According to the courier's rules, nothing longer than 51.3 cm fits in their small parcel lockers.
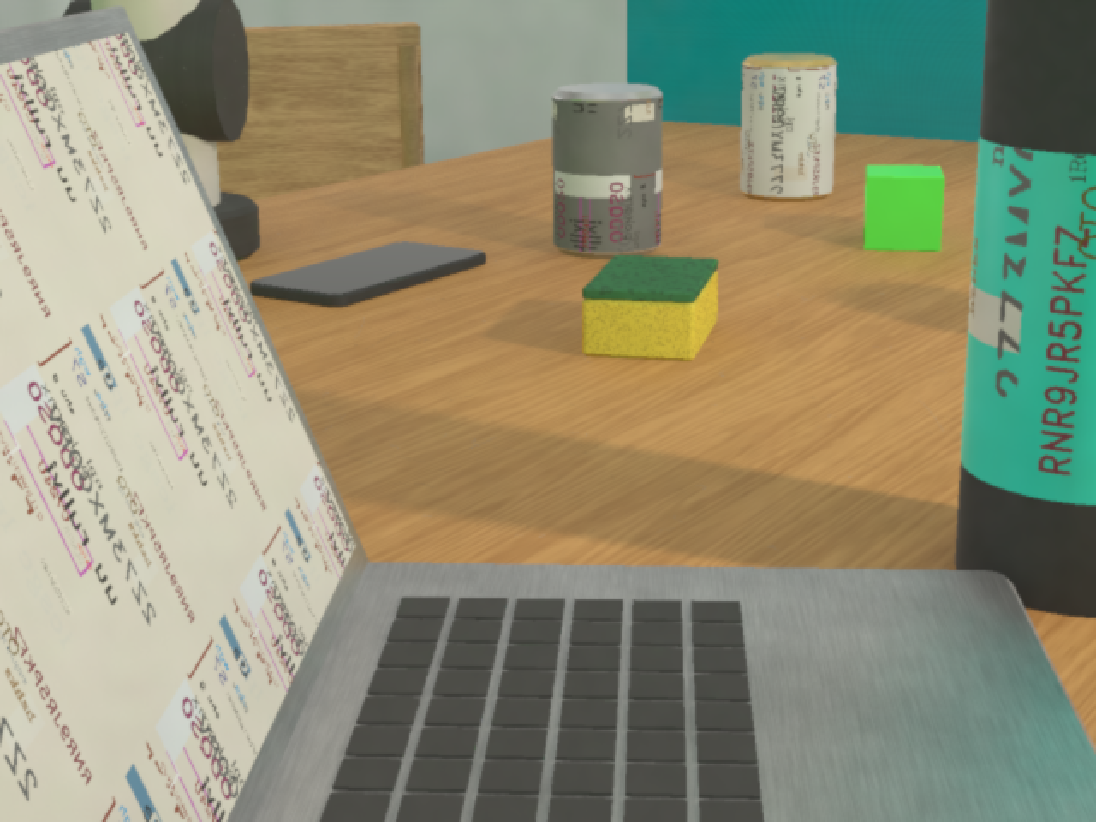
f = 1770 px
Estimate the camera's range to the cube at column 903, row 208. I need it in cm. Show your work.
Real size: about 5.1 cm
Endpoints: (866, 206), (943, 209)
Size in pixels = sqrt((943 - 866)^2 + (209 - 206)^2) = 77 px
Depth = focal length * real size / size in pixels = 1770 * 5.1 / 77 = 117.2 cm
